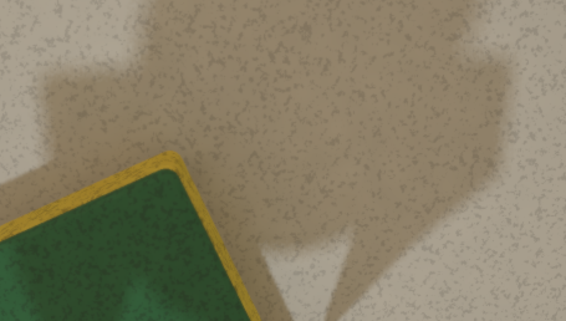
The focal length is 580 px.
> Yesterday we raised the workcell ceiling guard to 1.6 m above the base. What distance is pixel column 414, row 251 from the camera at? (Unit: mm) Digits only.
177
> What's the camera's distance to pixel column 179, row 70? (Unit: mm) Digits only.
154
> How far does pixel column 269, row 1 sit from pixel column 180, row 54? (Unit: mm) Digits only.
27
